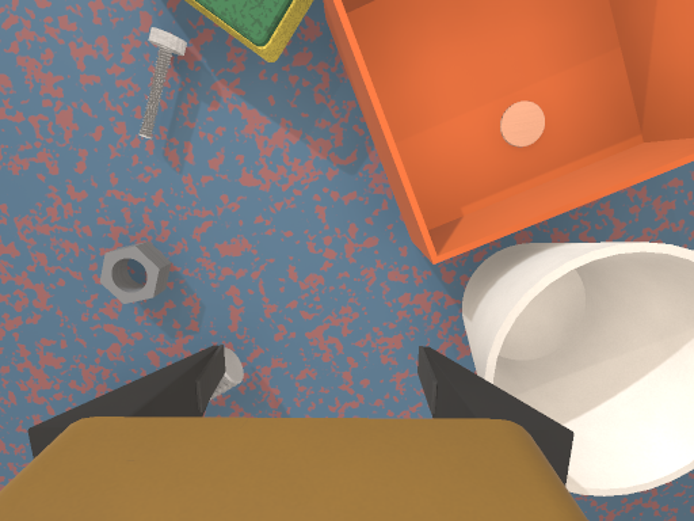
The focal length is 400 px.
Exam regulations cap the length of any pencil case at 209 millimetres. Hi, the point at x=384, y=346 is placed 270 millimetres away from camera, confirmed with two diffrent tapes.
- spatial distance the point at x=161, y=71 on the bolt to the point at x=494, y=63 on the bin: 187 millimetres
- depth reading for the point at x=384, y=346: 270 millimetres
